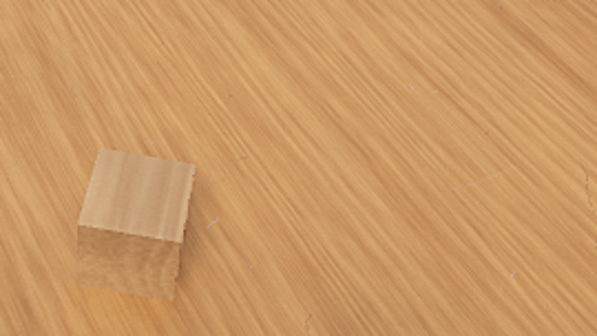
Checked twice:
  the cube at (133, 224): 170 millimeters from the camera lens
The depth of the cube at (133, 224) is 170 millimeters.
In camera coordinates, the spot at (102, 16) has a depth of 238 millimeters.
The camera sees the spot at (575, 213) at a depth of 222 millimeters.
